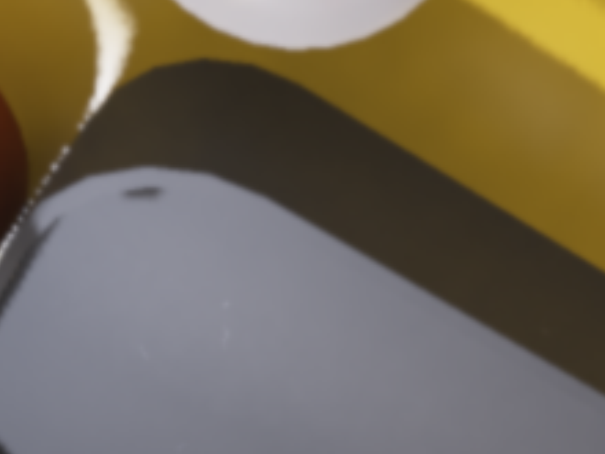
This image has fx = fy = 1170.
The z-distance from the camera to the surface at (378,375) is 7 inches.
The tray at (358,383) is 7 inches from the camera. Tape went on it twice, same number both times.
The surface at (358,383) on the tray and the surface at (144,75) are 2.2 inches apart.
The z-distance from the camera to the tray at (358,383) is 7 inches.
